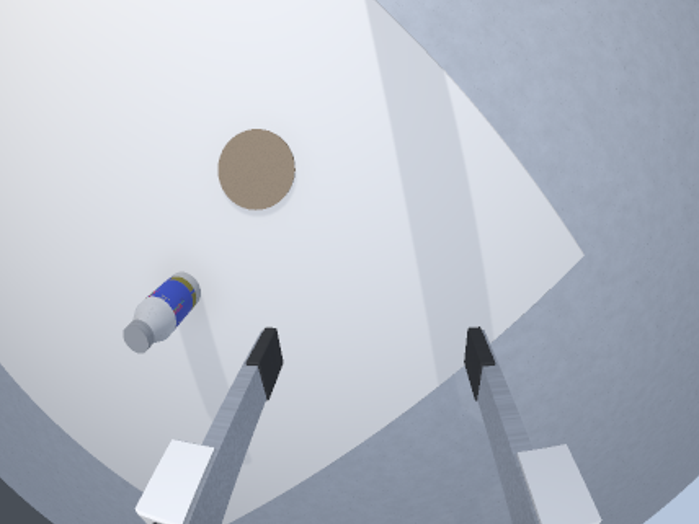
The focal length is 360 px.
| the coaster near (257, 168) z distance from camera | 35.8 cm |
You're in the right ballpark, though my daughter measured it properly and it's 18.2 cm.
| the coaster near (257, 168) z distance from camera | 18.2 cm |
